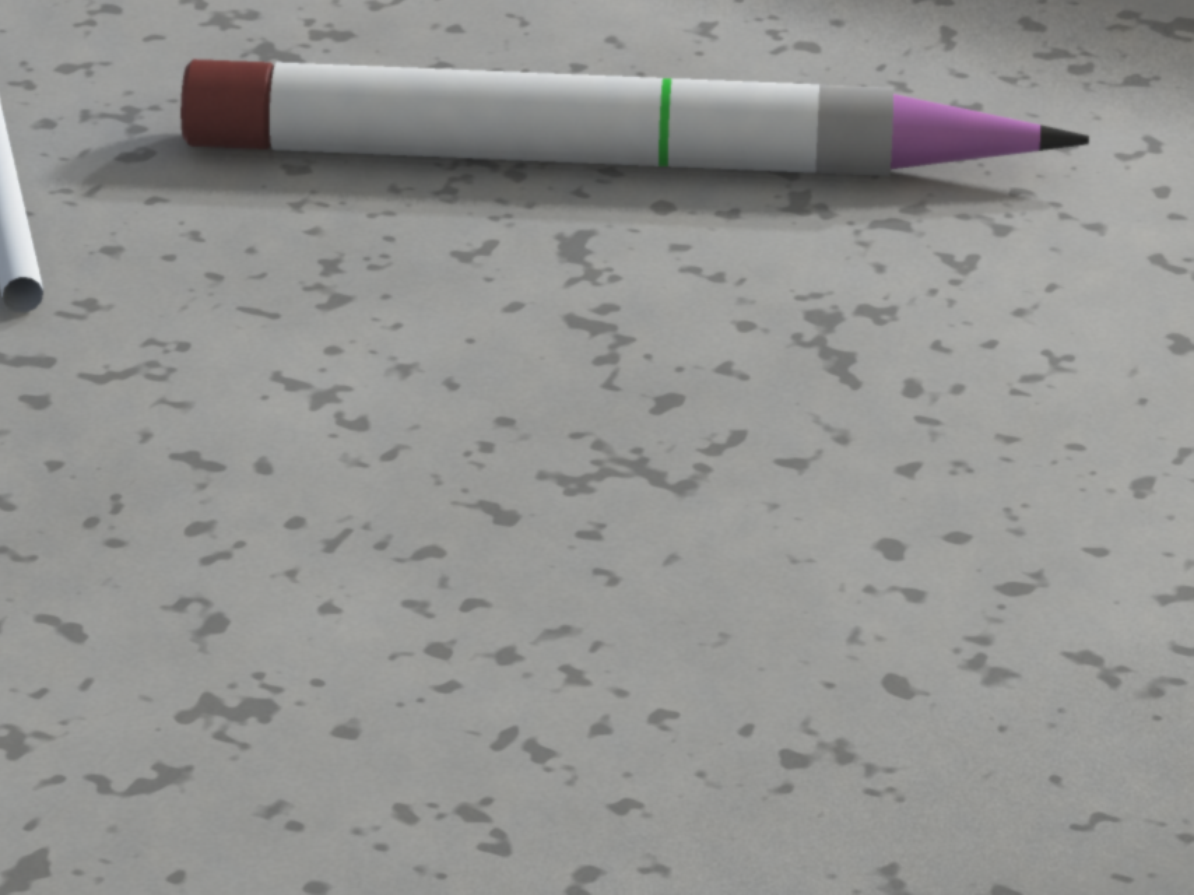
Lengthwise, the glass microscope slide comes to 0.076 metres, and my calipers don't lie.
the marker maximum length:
0.141 metres
